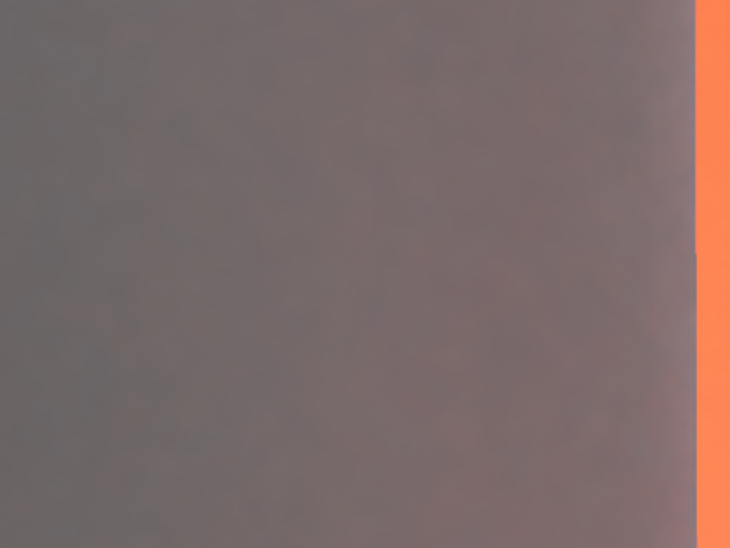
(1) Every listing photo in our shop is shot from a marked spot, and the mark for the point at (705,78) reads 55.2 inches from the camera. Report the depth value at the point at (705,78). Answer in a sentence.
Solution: It's 55.2 inches away.
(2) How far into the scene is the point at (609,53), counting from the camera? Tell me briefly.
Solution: Depth: 24.5 inches.
